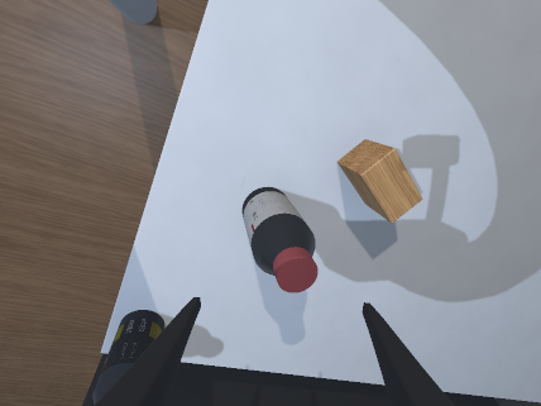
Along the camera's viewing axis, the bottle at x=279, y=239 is 21 cm out.
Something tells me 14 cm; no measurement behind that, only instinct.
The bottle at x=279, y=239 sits 21 cm from the camera.
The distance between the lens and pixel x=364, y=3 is 26 cm.
